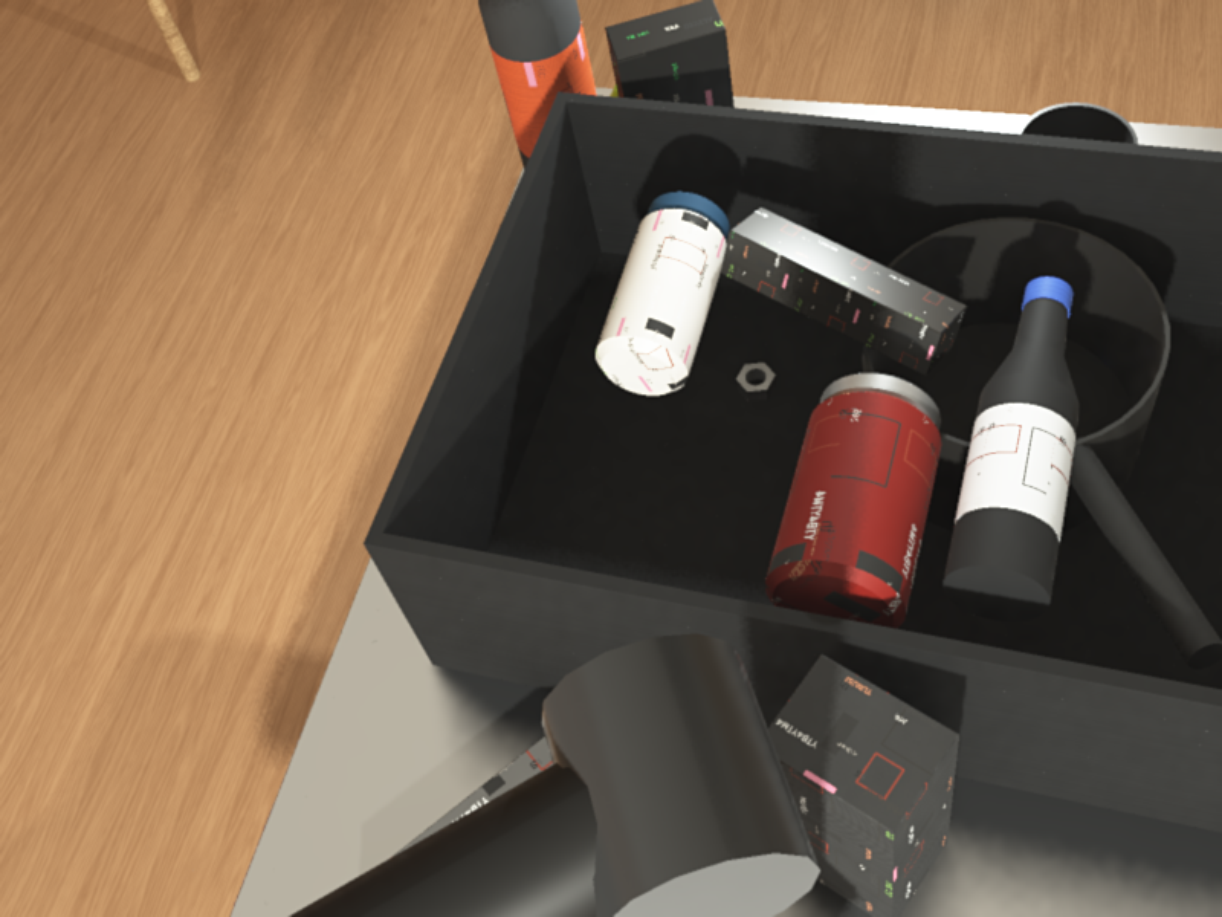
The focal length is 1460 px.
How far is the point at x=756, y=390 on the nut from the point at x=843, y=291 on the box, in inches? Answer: 6.4
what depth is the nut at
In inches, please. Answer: 43.5
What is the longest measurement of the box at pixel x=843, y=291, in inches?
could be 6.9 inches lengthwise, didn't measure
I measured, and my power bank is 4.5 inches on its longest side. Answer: 6.5
